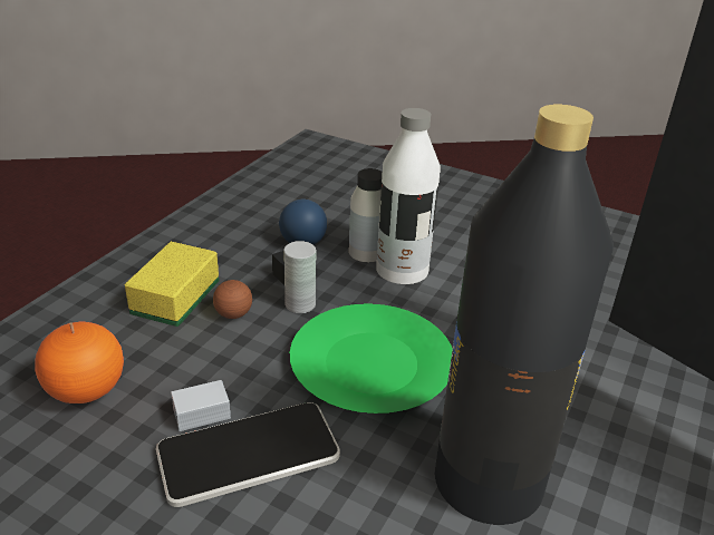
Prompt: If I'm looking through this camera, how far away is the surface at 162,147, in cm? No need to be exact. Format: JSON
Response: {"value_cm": 314}

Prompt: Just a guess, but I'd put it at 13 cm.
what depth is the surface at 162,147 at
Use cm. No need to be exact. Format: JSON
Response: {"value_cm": 314}

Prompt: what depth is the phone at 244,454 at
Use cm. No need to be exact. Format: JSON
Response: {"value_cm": 58}

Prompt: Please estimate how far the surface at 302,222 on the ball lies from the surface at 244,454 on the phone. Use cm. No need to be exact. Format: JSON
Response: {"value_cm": 31}

